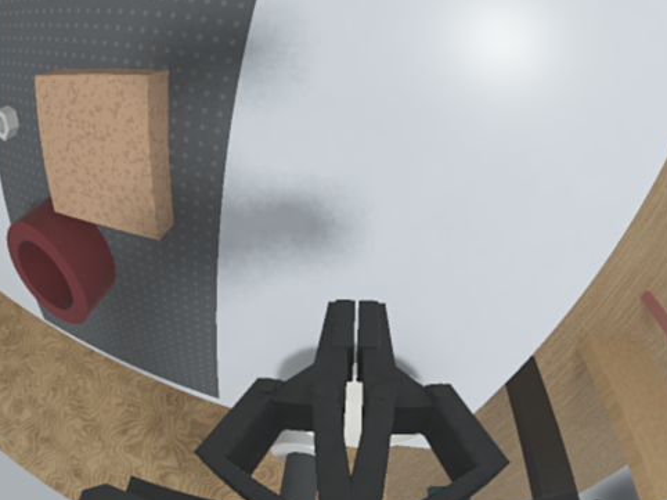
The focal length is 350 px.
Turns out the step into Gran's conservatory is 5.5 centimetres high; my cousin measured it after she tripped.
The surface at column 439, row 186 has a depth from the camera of 20.4 centimetres.
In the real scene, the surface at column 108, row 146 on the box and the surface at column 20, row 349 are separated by 64.4 centimetres, point to point.
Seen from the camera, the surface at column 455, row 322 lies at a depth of 26.6 centimetres.
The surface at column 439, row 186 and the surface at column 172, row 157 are 17.7 centimetres apart.
